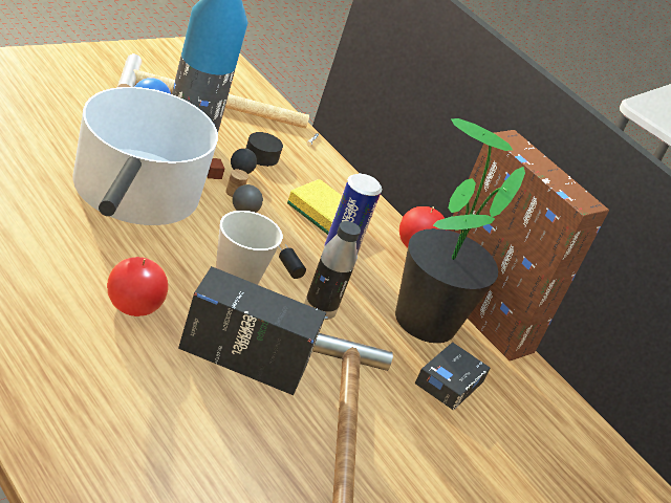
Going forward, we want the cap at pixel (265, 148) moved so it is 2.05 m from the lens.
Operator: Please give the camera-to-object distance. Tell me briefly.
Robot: It's about 1.92 m away.
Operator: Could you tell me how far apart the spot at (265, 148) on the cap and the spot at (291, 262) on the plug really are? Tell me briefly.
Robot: Looks like 0.29 m.
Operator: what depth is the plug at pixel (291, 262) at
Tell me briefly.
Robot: Somewhere near 1.7 m.
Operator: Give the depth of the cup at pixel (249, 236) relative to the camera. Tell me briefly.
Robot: Close to 1.66 m.
